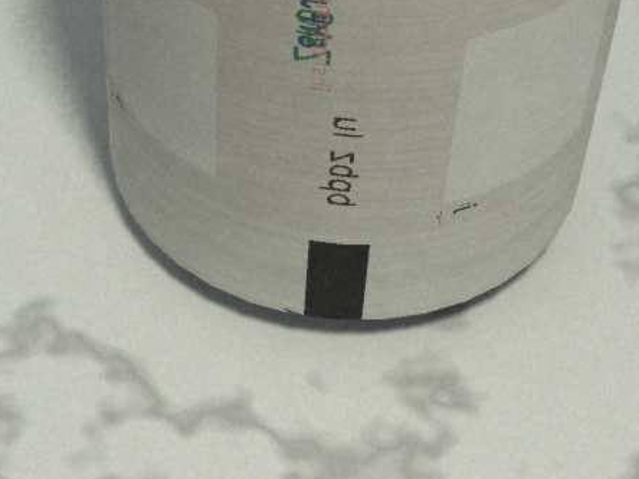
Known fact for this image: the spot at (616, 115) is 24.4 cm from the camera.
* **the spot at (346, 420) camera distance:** 20.9 cm
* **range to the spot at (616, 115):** 24.4 cm
